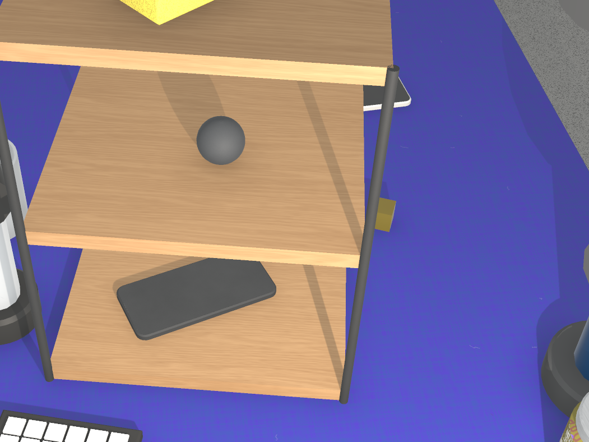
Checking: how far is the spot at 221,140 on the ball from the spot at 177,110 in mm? 103
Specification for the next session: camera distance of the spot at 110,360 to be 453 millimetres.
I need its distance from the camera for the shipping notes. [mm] 904
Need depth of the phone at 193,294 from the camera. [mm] 960
